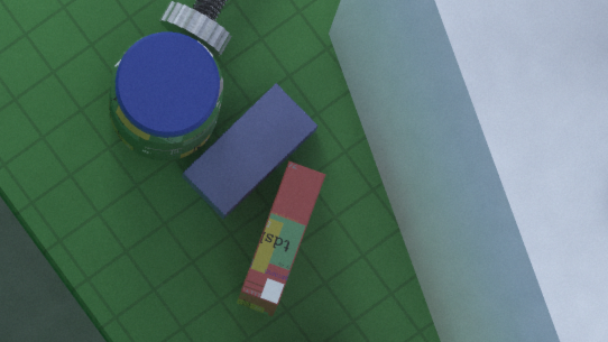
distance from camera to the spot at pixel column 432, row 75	261 centimeters
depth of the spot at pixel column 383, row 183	303 centimeters
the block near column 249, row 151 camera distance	301 centimeters
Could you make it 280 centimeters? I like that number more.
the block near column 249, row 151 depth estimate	301 centimeters
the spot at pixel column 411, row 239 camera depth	299 centimeters
